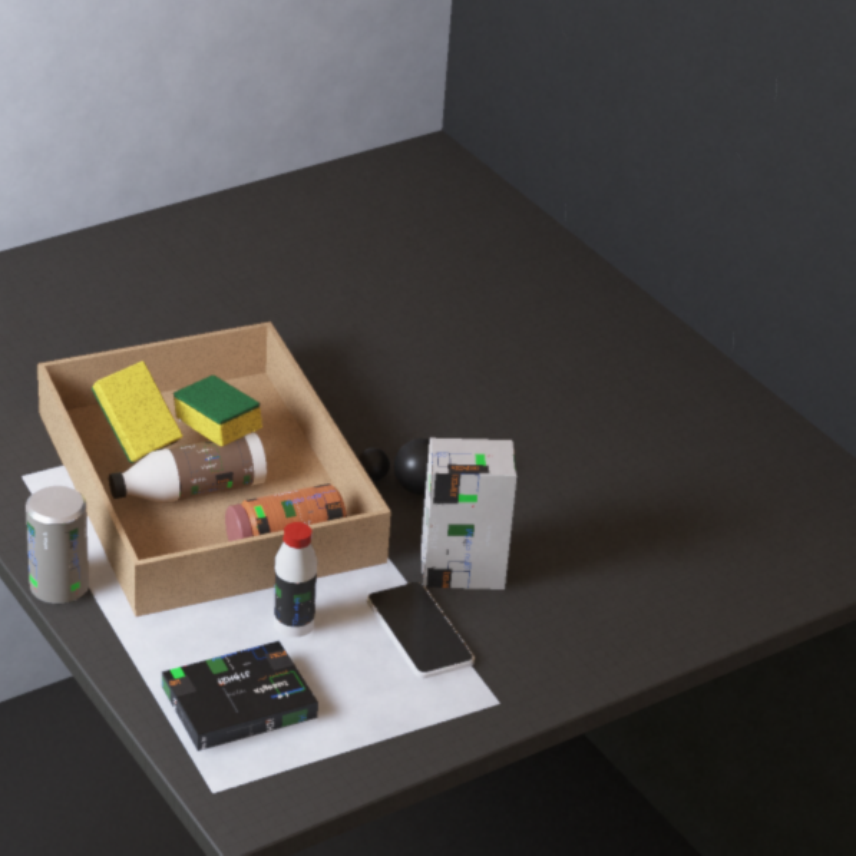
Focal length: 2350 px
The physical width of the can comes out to 0.06 m.
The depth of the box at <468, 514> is 2.59 m.
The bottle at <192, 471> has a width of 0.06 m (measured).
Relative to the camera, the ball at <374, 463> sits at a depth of 2.78 m.
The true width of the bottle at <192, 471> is 0.06 m.
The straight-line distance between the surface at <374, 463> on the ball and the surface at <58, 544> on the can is 0.43 m.
